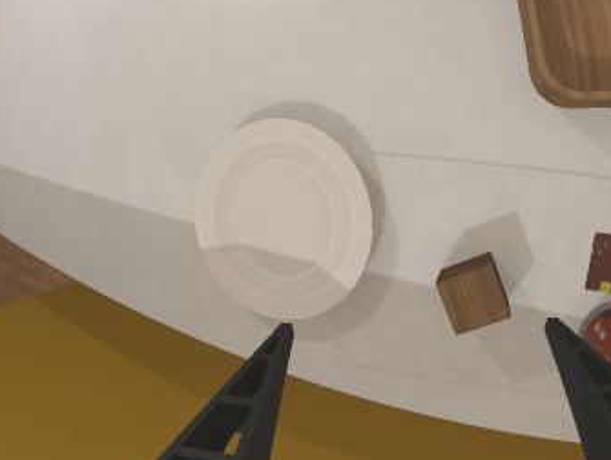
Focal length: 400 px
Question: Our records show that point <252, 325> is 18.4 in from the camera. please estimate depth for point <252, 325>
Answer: 18.4 in

